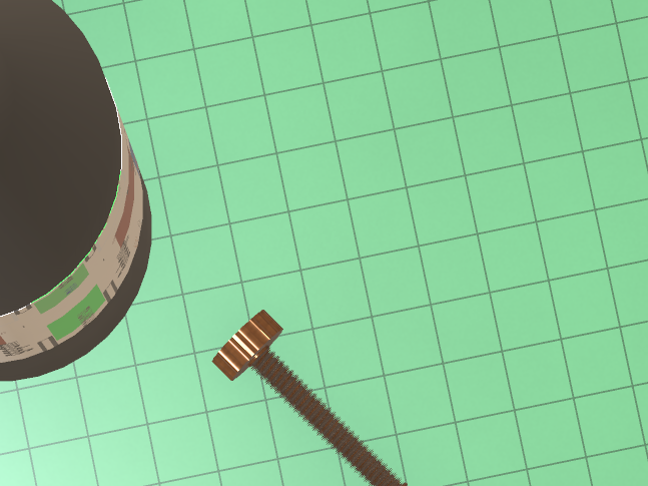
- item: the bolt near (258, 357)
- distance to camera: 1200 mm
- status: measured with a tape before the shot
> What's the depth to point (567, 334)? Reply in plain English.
The camera is 1212 mm from point (567, 334).
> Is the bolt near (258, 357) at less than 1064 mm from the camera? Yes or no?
no
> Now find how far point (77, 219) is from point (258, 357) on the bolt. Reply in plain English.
I get 176 mm.
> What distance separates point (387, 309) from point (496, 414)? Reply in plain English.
It comes to 39 mm.
